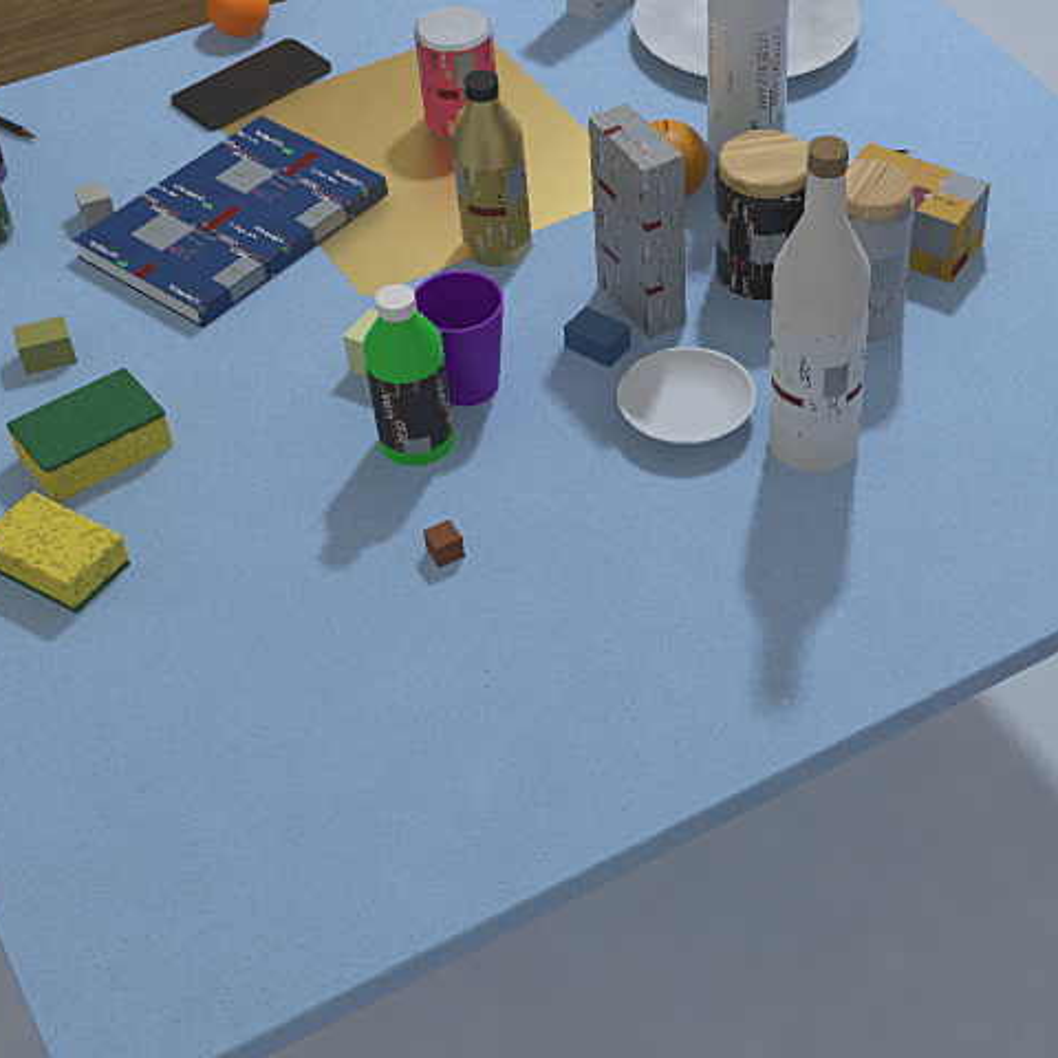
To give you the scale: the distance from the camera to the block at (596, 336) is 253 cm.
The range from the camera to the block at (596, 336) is 253 cm.
